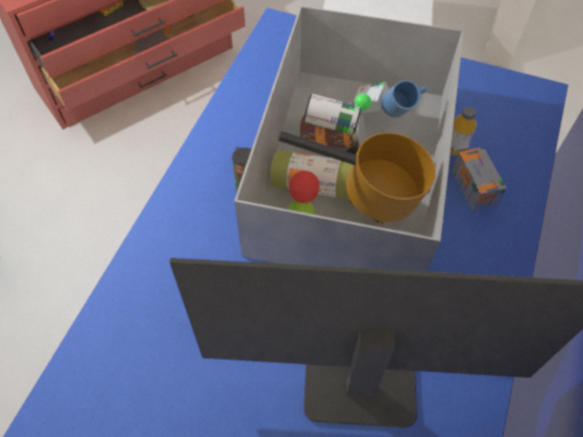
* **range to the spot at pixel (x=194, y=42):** 255.1 cm
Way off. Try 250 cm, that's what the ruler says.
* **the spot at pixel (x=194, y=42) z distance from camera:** 250 cm
